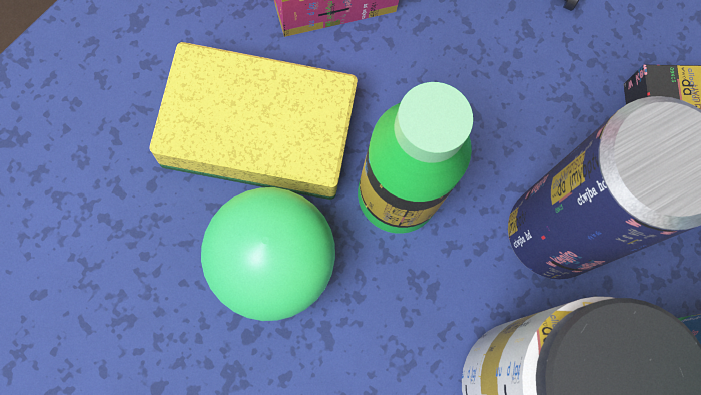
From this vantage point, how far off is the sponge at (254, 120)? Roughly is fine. The distance from the camera to the sponge at (254, 120) is 15 inches.
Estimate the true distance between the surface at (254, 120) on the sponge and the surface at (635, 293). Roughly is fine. The segment joining the surface at (254, 120) on the sponge and the surface at (635, 293) has a length of 9 inches.
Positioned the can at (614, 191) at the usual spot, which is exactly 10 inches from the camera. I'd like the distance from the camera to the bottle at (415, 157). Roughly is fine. The range from the camera to the bottle at (415, 157) is 11 inches.
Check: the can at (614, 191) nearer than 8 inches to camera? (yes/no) no
